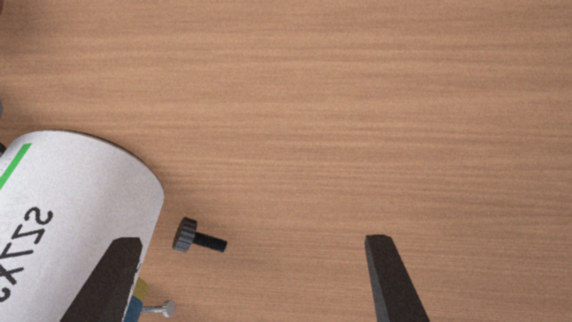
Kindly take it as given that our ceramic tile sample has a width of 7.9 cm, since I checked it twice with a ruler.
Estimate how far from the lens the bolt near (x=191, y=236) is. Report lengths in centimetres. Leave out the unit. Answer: 20.9
